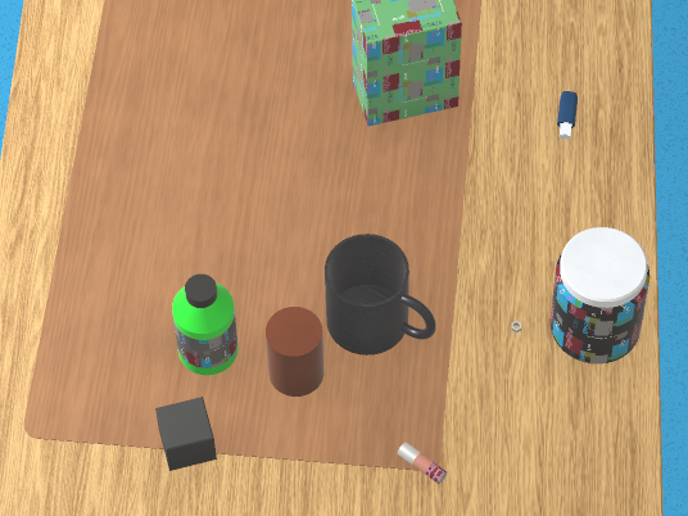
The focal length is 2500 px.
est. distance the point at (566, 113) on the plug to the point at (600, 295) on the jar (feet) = 1
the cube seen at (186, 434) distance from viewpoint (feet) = 8
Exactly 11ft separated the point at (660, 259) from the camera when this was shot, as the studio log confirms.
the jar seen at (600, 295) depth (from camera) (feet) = 8
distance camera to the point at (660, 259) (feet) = 11
